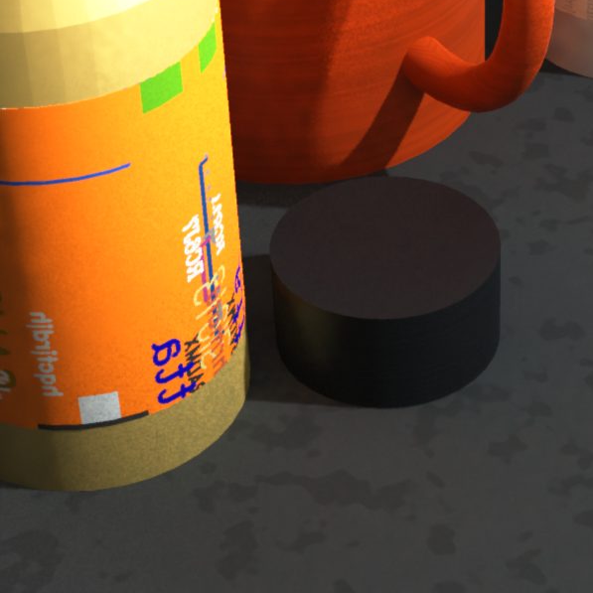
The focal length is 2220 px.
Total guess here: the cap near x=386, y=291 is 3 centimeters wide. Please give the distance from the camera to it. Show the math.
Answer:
Physical span: about 4.3 cm
Edge pixels: (272, 292), (500, 292)
Span in pixels = 500 - 272 = 228 px
Distance = focal length * physical span / span in pixels = 2220 * 4.3 / 228 = 41.9 cm
